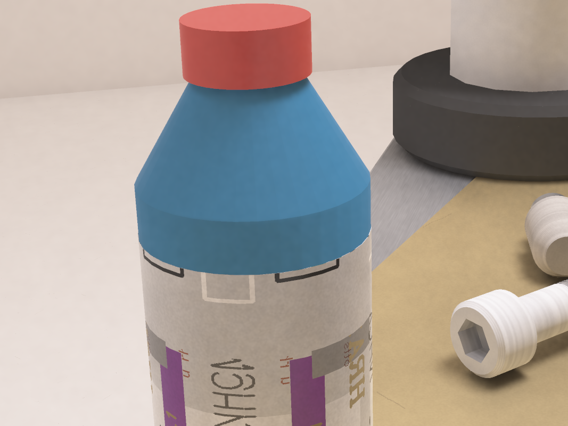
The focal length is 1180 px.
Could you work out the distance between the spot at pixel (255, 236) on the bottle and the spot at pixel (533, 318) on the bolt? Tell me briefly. Around 14.1 cm, point to point.
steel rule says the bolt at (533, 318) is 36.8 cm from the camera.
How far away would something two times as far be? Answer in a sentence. Going by the figure you gave, it's 73.6 cm.
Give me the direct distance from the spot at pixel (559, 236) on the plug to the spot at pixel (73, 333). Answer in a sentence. I get 146.8 cm.
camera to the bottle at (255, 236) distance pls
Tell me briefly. Depth: 25.9 cm.
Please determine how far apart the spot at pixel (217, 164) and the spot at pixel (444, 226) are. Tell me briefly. Straight line: 23.9 cm.
